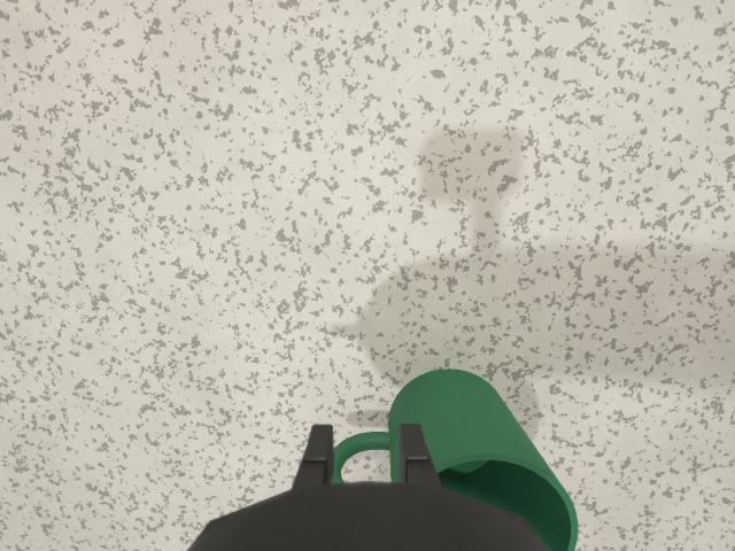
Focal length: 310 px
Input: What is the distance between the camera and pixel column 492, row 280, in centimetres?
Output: 19.2 cm.
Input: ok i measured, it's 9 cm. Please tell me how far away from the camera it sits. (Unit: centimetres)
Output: 9 cm.
